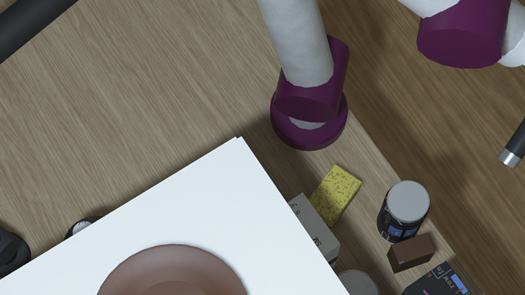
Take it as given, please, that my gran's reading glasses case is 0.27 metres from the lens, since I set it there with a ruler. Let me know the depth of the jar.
1.5 metres.

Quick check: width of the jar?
0.07 metres.

